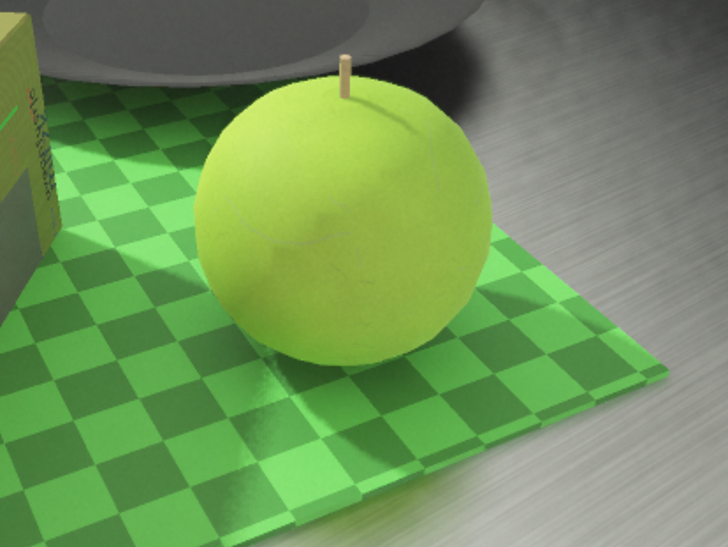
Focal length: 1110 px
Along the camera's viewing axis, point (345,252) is 0.245 m out.
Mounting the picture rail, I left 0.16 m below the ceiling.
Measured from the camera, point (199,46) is 0.44 m away.
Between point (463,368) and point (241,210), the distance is 0.076 m.
